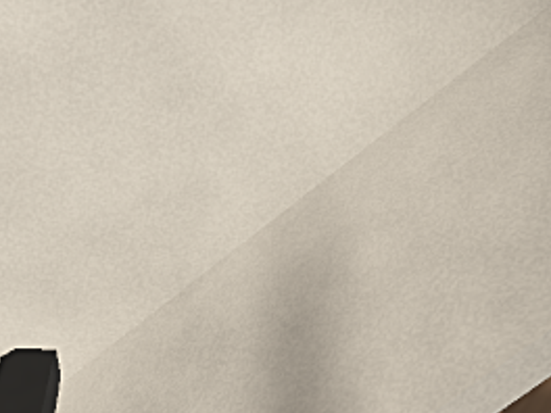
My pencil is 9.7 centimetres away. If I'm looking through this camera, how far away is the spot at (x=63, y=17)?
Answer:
15.9 centimetres
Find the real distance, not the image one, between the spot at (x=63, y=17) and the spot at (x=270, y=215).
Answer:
5.5 centimetres
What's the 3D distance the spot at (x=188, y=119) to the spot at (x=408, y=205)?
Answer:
4.2 centimetres
